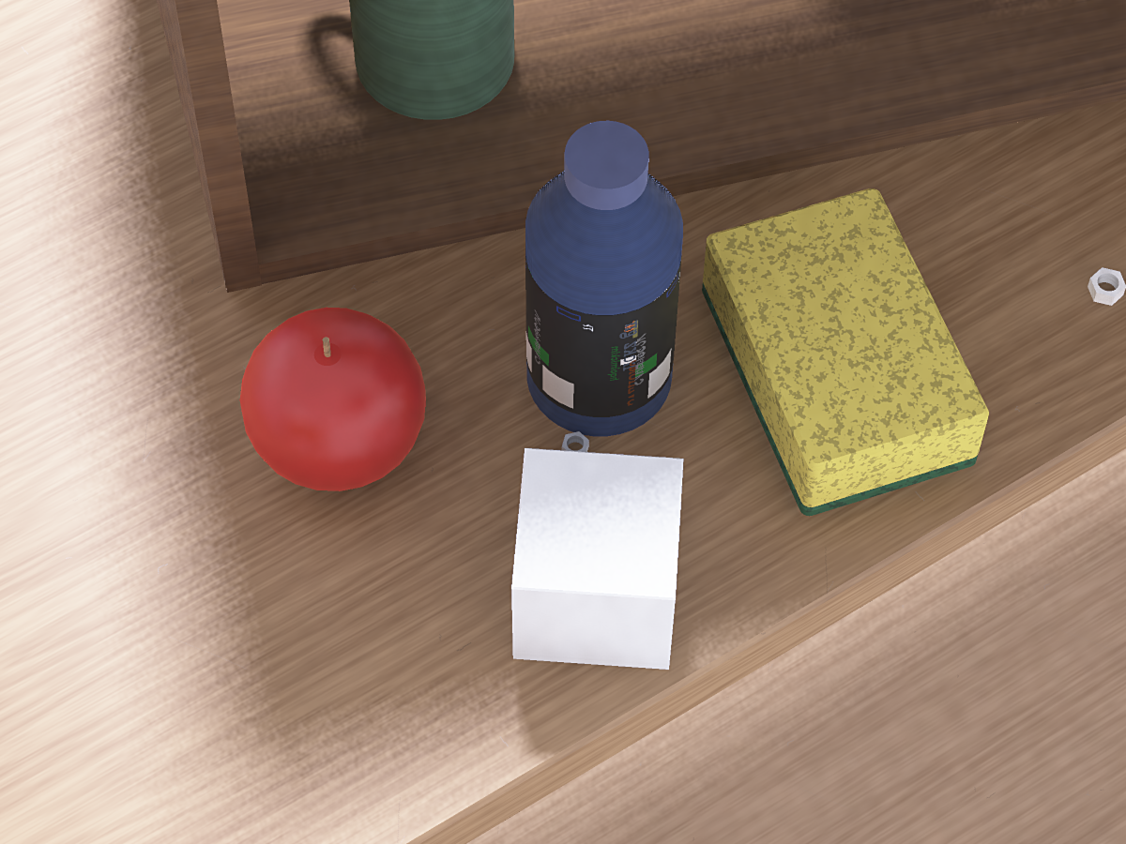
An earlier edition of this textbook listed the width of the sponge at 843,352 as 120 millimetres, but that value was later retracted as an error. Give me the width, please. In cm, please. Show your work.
Distance ≈ 109.0 cm
Edge pixels: (747, 392), (937, 307)
Apparent span = √((937 − 747)² + (392 − 307)²) = 208 px
Focal length ≈ 2770 px
True span = distance × apparent span / focal length = 109.0 × 208 / 2770 = 8.2 cm
